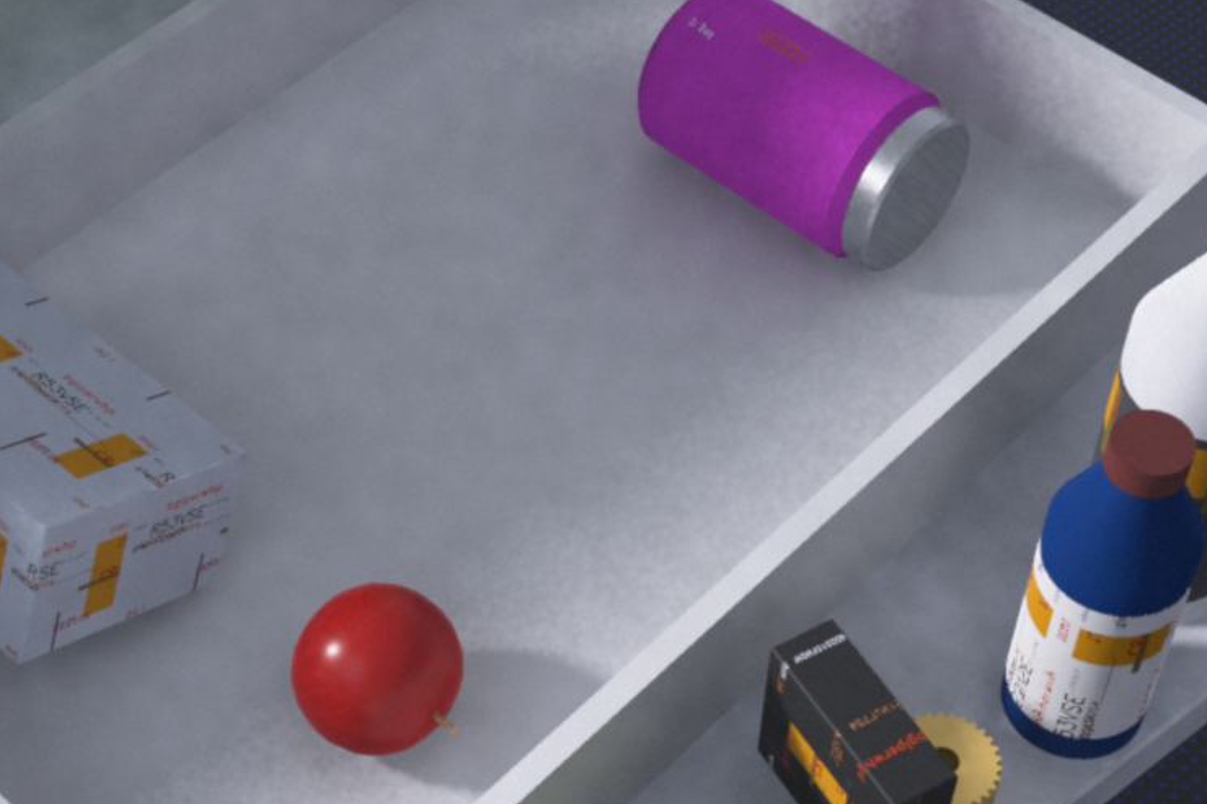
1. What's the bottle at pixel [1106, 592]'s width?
I'd estimate 5.6 cm.
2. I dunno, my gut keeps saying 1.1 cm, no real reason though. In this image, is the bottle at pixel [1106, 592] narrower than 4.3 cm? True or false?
false
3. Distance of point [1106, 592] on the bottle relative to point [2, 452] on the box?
Just about 41.2 cm.
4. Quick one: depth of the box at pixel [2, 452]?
Roughly 91.9 cm from the viewpoint.
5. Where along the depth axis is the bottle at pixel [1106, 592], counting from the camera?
The bottle at pixel [1106, 592] sits about 87.3 cm away.
